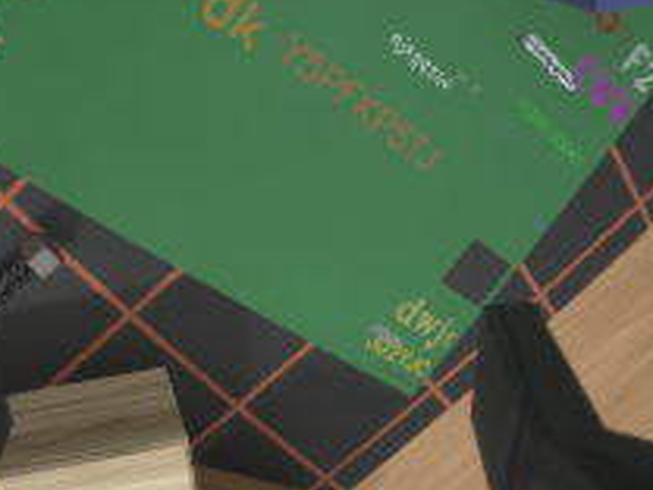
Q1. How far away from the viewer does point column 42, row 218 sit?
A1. 18.3 centimetres.

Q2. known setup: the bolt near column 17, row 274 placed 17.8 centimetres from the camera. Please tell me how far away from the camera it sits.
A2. 17.8 centimetres.

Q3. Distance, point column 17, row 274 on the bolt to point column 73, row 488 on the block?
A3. 5.2 centimetres.

